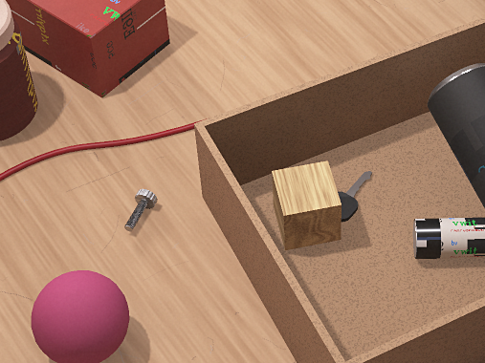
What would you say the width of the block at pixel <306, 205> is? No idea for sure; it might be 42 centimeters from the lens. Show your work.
Distance ≈ 77.0 cm
Endpoints: (274, 211), (339, 198)
Size in pixels = sqrt((339 - 274)^2 + (211 - 198)^2) = 66 px
Focal length ≈ 1220 px
True size = distance * size in pixels / focal length = 77.0 * 66 / 1220 = 4.2 cm
